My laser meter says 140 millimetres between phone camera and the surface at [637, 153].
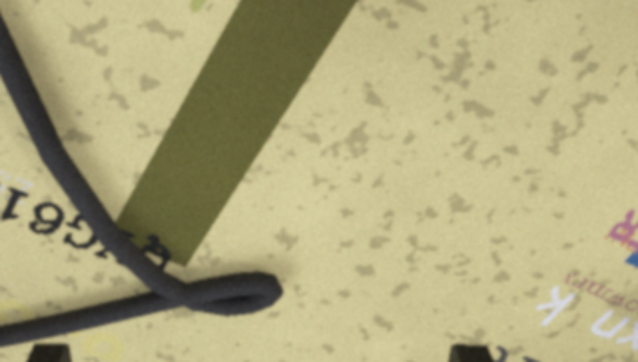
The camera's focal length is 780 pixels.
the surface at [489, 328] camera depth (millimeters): 162
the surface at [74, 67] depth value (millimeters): 119
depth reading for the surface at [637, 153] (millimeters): 140
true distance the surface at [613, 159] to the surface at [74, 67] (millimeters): 92
